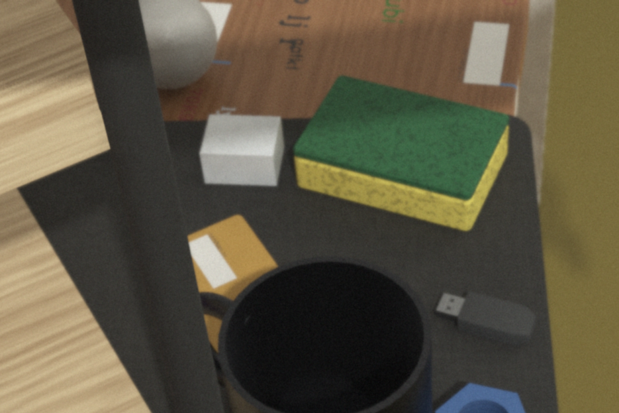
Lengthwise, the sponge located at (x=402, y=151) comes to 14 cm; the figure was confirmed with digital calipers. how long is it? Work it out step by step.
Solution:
Actual span ≈ 14.0 cm (as stated)
There's nothing to calculate: the length is 14.0 cm.
